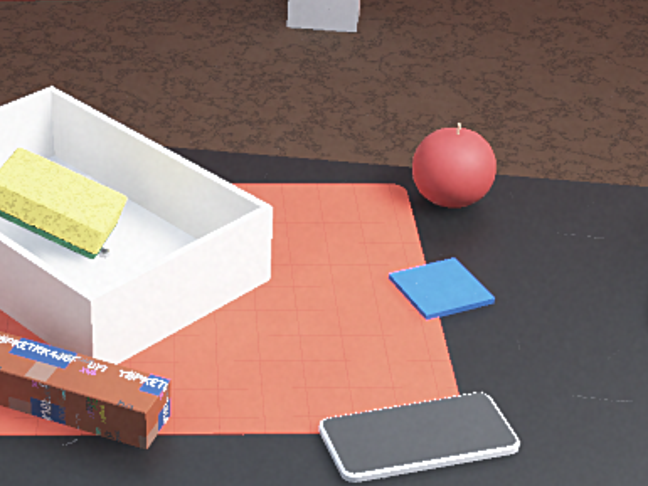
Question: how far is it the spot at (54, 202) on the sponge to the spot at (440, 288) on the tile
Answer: It's about 34.4 centimetres.

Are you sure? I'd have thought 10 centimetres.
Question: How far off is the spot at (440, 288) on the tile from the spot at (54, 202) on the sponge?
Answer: ~34.4 centimetres

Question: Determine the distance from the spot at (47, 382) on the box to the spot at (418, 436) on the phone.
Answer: Somewhere around 28.2 centimetres.

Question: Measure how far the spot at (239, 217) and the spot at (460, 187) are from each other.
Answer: Looks like 22 centimetres.

